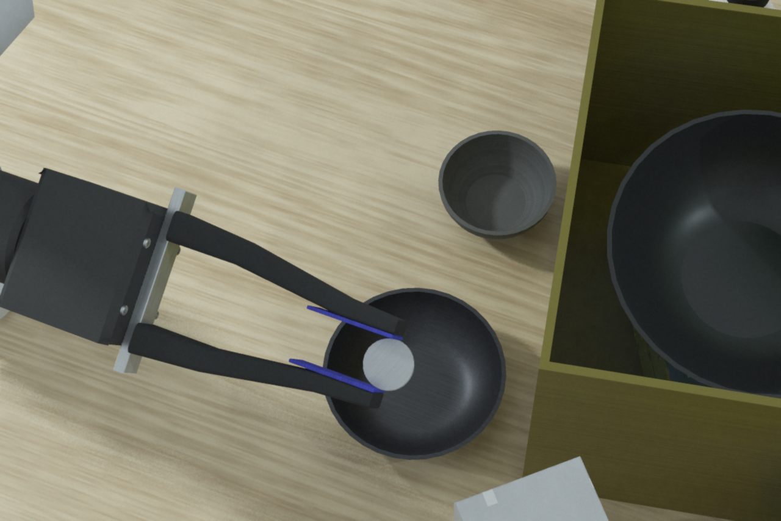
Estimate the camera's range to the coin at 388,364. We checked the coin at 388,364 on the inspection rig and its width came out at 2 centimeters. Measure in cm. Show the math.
Actual span = 2.0 cm (from the question)
Edges: (363, 364), (413, 364)
Apparent span = 413 - 363 = 50 px
Focal length ~ 1640 px
Distance from the camera = focal length * actual span / apparent span = 1640 * 2.0 / 50 = 65.6 cm
